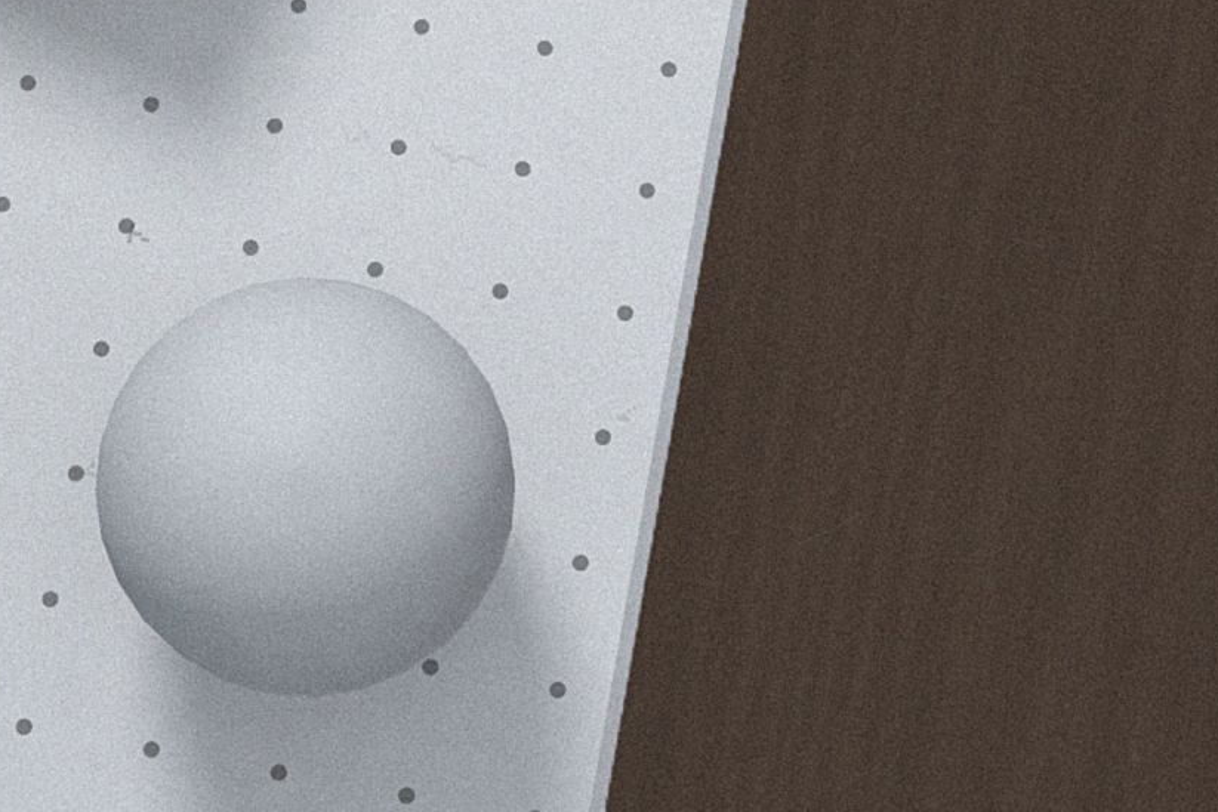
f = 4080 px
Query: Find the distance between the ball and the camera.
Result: Around 52.5 centimeters.
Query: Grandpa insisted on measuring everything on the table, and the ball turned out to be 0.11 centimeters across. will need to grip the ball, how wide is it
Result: About 5.5 centimeters, going by the photo. Is 0.11 centimeters a typo?
